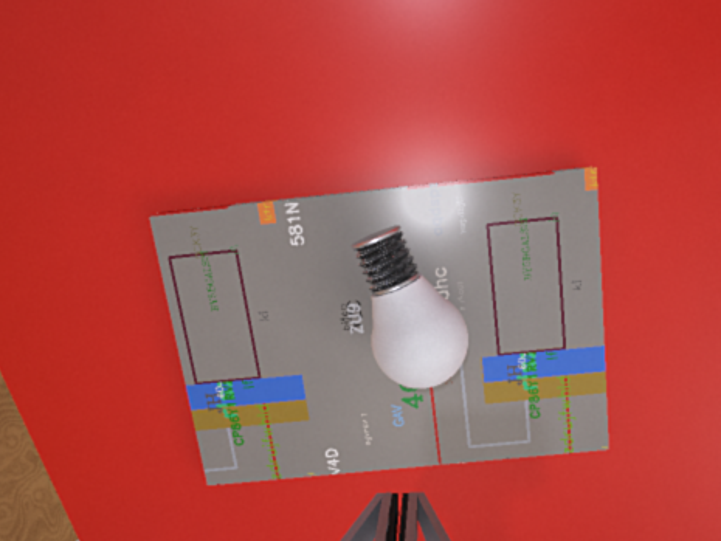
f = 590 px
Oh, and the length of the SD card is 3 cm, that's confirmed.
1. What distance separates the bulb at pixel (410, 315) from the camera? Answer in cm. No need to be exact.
27 cm
